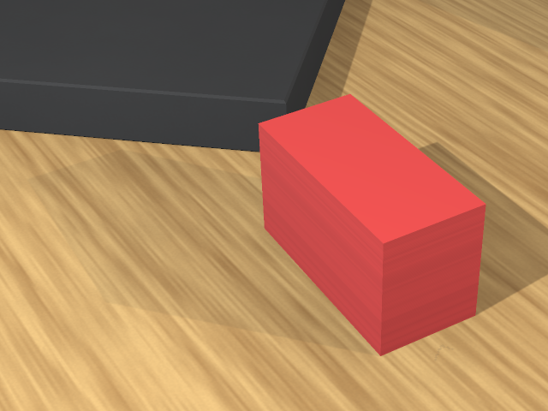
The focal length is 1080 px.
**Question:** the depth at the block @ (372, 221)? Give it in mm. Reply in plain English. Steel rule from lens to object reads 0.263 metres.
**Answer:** The camera sees the block @ (372, 221) at a depth of 263 mm.

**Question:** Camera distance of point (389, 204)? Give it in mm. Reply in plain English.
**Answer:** The depth at point (389, 204) is 268 mm.

